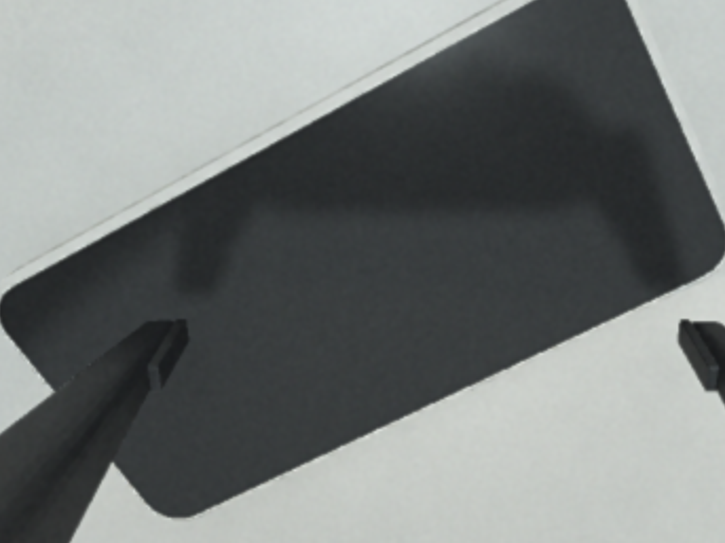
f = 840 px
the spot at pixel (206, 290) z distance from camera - 6.8 inches
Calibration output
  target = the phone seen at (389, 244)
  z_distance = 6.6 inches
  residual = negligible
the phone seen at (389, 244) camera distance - 6.6 inches
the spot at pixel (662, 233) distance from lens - 6.4 inches
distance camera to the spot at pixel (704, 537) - 8 inches
